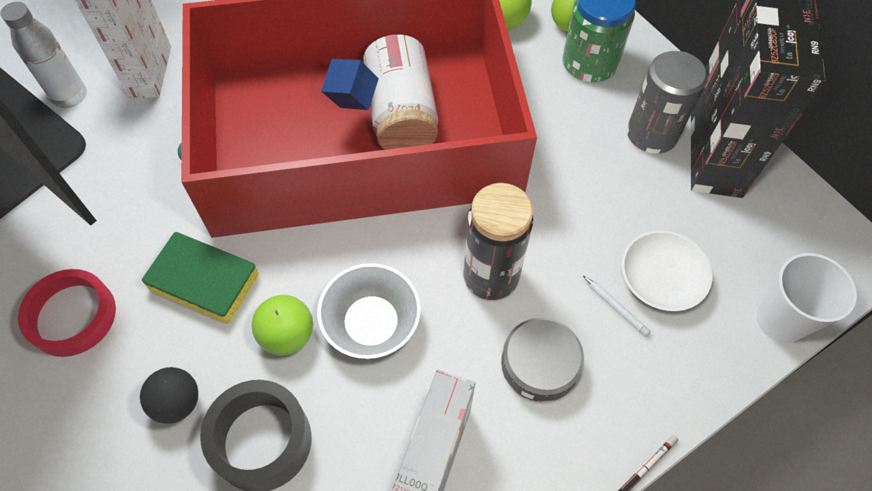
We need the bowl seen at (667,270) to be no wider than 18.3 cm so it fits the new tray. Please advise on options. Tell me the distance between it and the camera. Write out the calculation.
Real size ≈ 10.1 cm
Opposite edges: (625, 249), (708, 291)
Apparent size = √((708 - 625)² + (291 - 249)²) = 93 px
Focal length ≈ 730 px
Distance from the camera = focal length × real size / apparent size = 730 × 10.1 / 93 = 79.3 cm
